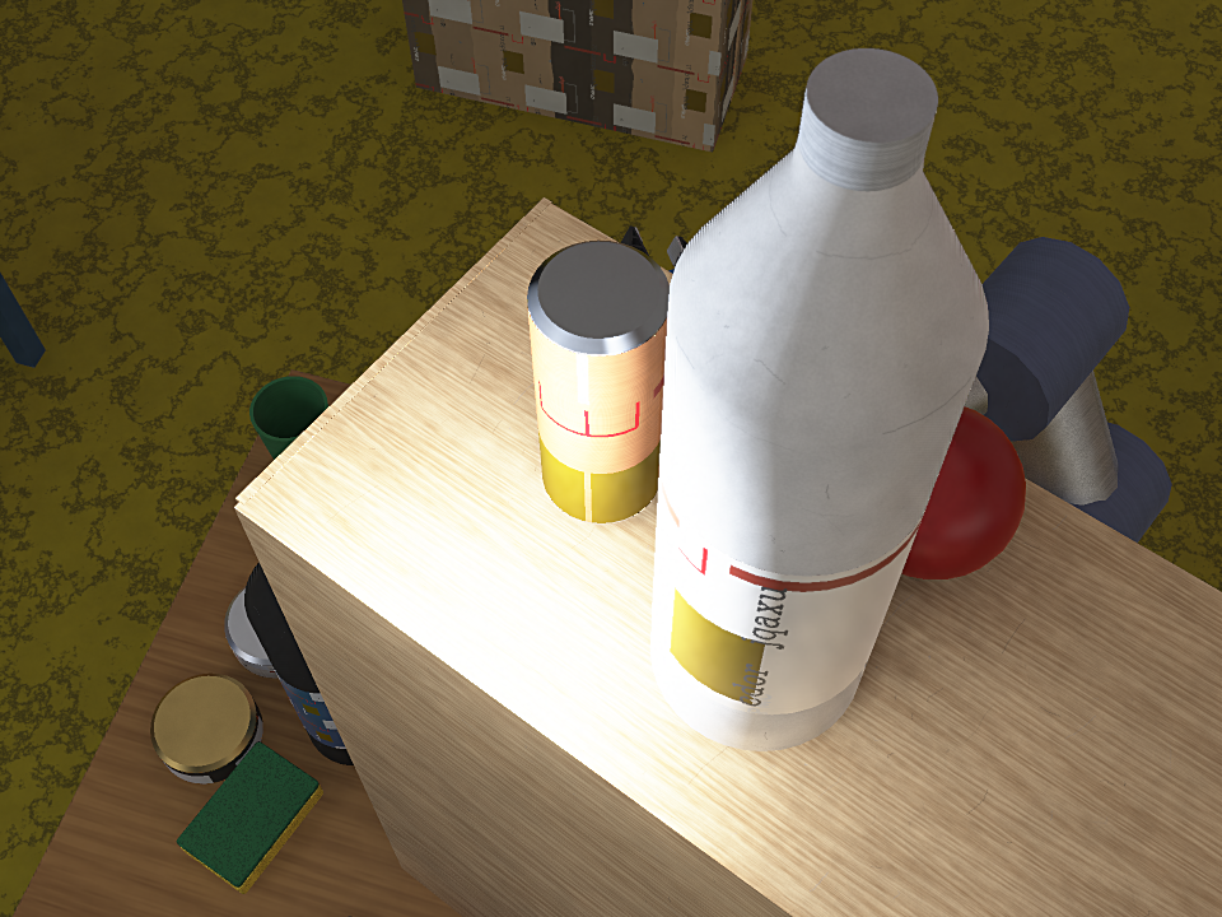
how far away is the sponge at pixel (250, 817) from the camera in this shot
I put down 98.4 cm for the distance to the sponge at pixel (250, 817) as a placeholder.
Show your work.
Actual size ≈ 9.9 cm
Endpoints: (209, 869), (291, 763)
Size in the image = √((291 − 209)² + (869 − 763)²) = 134 px
Focal length ≈ 1420 px
Depth = focal length × actual size ÷ size in the image = 1420 × 9.9 ÷ 134 = 104.9 cm
